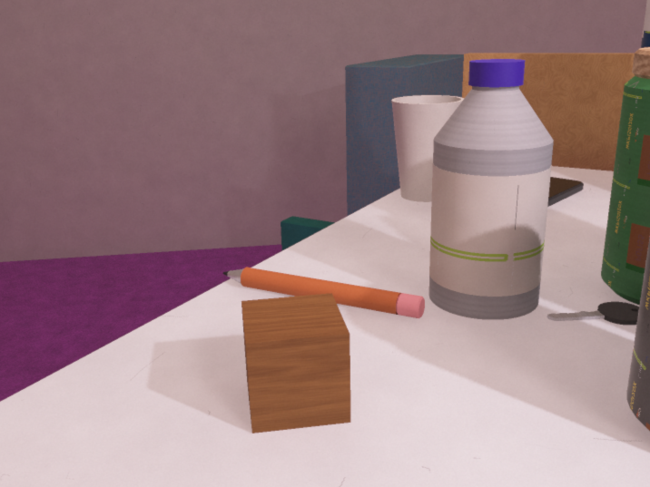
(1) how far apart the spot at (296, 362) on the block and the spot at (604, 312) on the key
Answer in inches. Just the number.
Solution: 8.1
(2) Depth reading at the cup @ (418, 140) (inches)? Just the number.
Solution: 23.8
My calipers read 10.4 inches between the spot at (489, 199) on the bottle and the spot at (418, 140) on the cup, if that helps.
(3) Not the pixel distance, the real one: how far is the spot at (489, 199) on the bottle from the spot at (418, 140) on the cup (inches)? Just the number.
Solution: 10.4
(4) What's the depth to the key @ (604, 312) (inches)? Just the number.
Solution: 15.8
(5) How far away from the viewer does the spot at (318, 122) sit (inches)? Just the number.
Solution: 122.8
